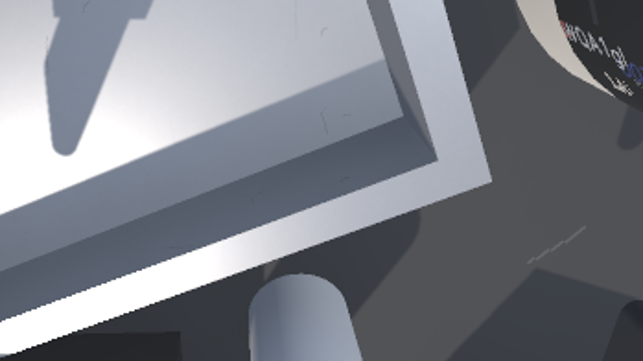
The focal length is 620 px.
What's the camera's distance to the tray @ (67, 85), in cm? Approximately 10.5 cm
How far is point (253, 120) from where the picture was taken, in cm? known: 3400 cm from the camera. Roughly 11.3 cm. The 3400 cm figure must have the wrong number or unit.
